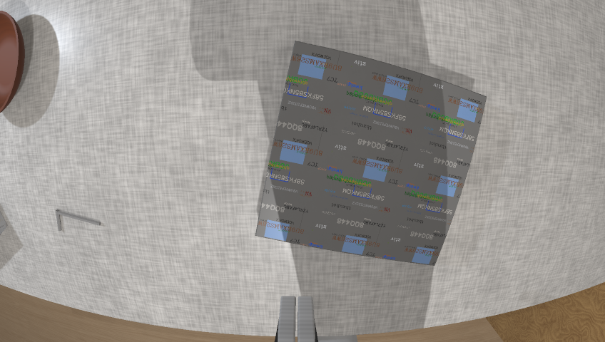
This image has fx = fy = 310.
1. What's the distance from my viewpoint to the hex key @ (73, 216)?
That's 272 millimetres.
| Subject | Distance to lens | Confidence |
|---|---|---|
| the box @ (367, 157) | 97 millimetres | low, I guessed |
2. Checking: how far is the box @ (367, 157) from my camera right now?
Roughly 234 millimetres from the viewpoint.
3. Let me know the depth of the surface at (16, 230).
283 millimetres from the camera.
